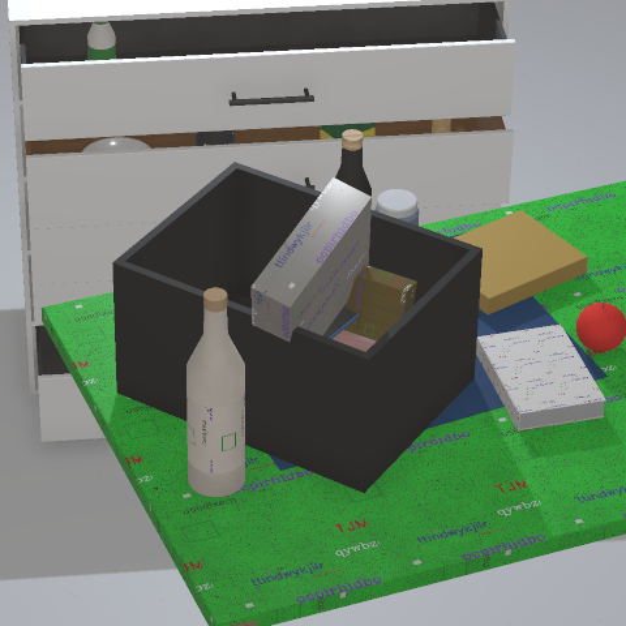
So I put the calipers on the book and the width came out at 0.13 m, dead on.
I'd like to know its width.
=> 0.13 m
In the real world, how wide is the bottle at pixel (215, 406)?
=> ~0.07 m
